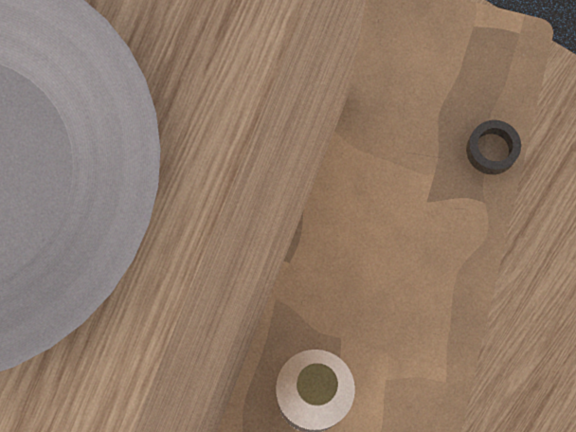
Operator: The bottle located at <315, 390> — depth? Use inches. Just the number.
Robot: 30.2
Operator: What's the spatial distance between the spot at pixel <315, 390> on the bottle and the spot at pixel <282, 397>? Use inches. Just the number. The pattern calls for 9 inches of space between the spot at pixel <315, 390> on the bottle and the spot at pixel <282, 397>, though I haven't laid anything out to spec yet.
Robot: 2
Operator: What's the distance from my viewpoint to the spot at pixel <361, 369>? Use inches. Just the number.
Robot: 37.4
